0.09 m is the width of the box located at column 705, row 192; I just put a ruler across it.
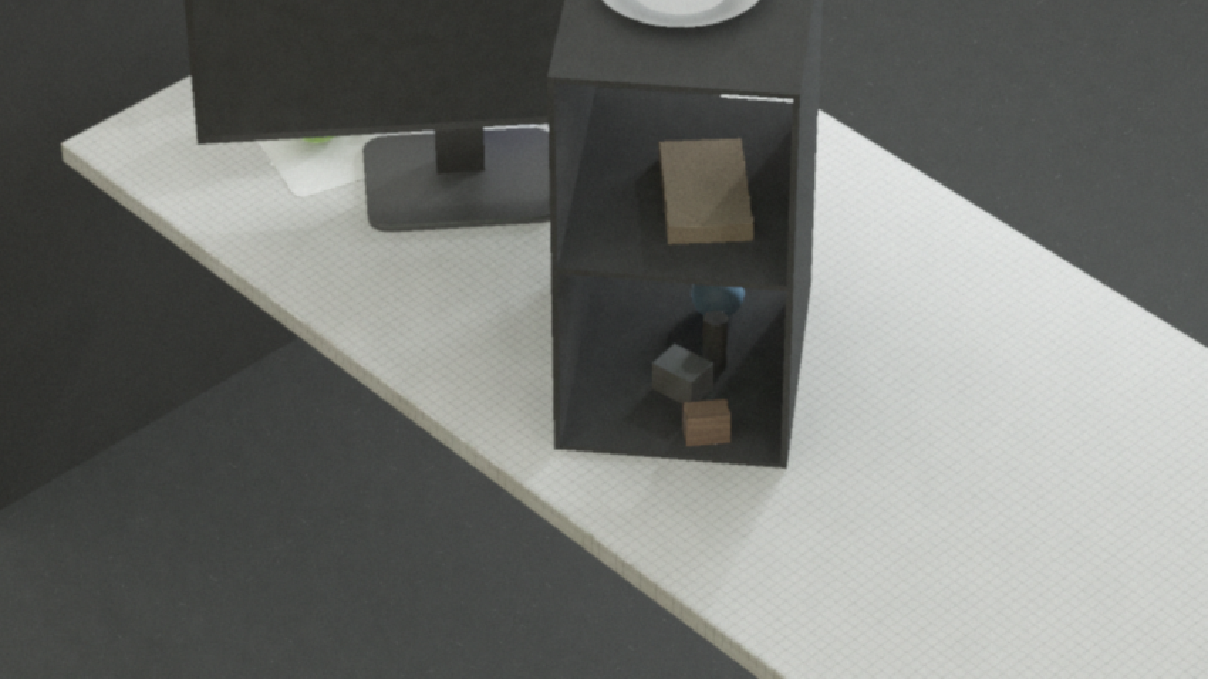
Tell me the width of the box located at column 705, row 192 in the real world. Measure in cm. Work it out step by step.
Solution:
True size: about 9.0 cm, as given
There's nothing to calculate: the width is 9.0 cm.
